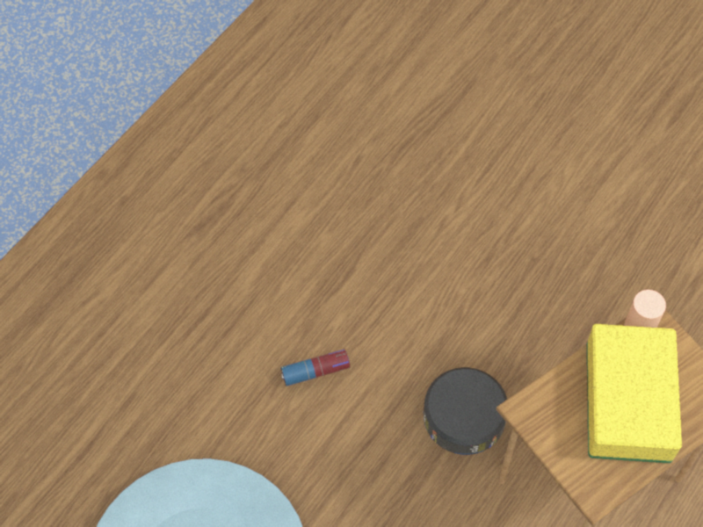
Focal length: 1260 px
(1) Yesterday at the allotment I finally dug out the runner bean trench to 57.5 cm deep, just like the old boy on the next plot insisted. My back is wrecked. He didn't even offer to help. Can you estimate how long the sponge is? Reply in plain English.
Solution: Along its longest axis, the sponge measures 11.4 cm.
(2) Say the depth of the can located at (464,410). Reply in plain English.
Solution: The camera depth at the can located at (464,410) is 126.4 cm.
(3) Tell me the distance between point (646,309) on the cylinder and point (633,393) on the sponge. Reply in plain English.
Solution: The Euclidean distance from point (646,309) on the cylinder to point (633,393) on the sponge measures 7.7 cm.
